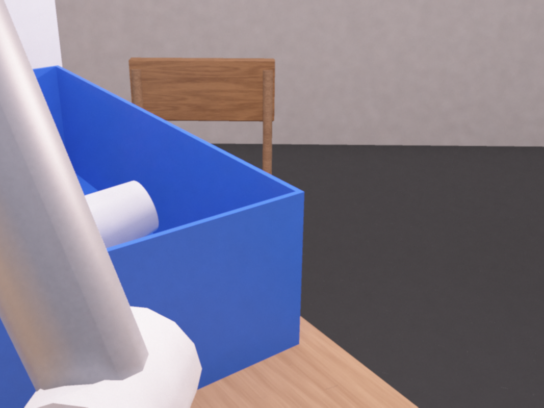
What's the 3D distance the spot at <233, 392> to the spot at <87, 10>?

~128.3 inches.

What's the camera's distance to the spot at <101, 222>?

~24.9 inches.

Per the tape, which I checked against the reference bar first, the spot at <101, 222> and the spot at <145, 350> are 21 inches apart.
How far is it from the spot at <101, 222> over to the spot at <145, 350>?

21 inches.

